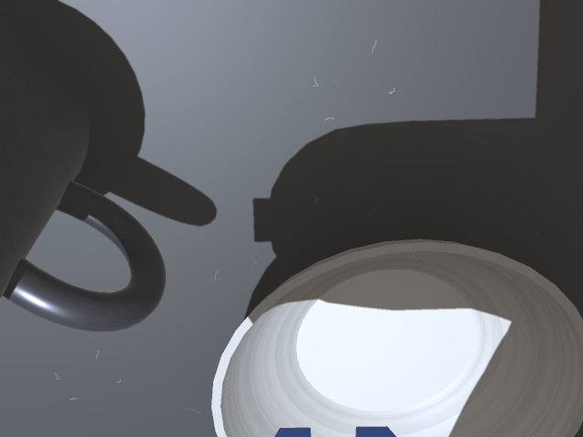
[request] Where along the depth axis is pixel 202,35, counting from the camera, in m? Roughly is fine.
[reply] 0.19 m.
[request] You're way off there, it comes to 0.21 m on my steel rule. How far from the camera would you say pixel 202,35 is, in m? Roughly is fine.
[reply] 0.21 m.
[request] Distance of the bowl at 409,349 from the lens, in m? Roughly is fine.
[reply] 0.27 m.
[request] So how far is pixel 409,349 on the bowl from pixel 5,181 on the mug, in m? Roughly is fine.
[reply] 0.18 m.
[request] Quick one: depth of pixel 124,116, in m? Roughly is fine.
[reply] 0.22 m.
